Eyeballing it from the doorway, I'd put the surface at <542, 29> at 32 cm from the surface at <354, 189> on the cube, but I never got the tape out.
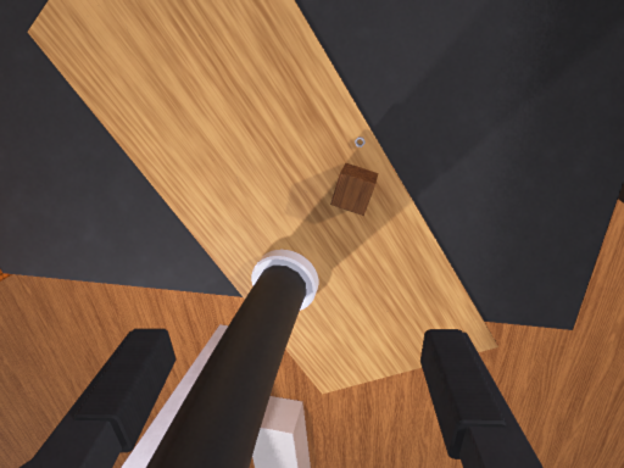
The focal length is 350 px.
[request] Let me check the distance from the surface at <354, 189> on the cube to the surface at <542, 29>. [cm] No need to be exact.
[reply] Approximately 21 cm.
